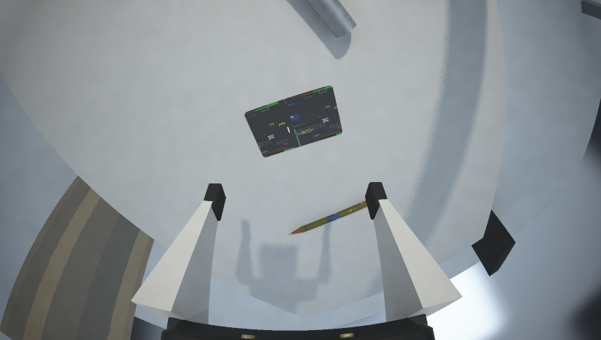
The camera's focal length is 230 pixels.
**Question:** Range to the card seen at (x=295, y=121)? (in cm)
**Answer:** About 21.9 centimeters

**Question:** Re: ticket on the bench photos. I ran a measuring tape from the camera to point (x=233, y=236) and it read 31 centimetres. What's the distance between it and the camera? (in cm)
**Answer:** 31 centimeters

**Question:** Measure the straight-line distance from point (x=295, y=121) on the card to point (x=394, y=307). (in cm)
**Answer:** About 17.6 centimeters

